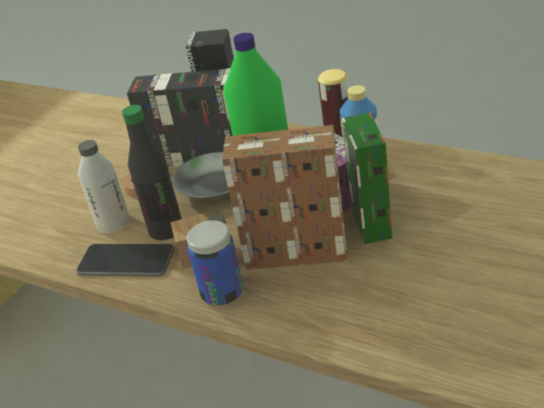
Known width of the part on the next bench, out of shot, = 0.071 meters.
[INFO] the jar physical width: 0.063 meters
